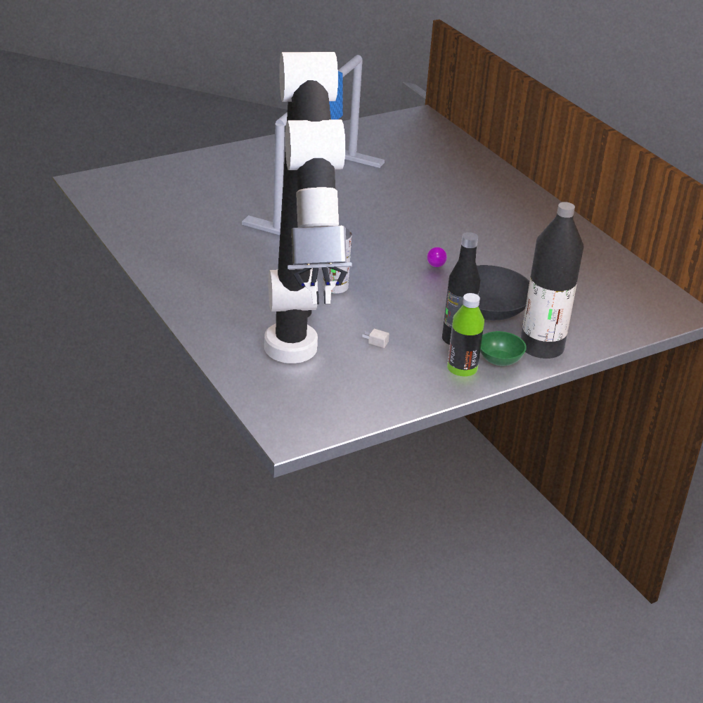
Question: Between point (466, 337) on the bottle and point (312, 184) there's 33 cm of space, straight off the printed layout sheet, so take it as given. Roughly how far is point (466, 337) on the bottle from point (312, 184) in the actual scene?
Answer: 33 cm.

